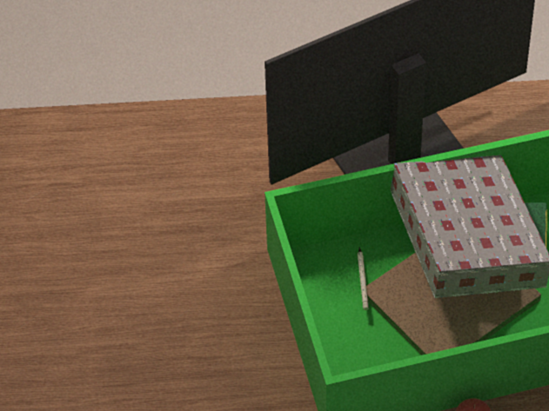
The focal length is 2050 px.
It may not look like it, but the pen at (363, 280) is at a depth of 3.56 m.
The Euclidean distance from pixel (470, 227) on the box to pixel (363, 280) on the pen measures 0.25 m.
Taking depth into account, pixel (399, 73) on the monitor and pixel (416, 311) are 0.41 m apart.
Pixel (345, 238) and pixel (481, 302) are 0.28 m apart.
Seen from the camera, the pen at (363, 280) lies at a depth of 3.56 m.
